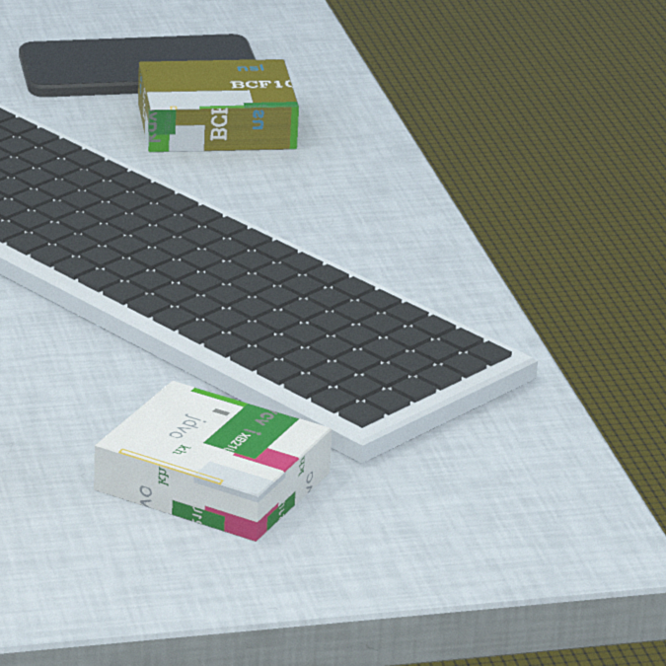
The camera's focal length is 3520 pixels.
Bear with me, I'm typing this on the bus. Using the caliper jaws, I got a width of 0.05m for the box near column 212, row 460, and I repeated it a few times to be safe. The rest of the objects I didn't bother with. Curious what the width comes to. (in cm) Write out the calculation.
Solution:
Physical size = 5.0 cm, as given
Answer: 5.0 cm
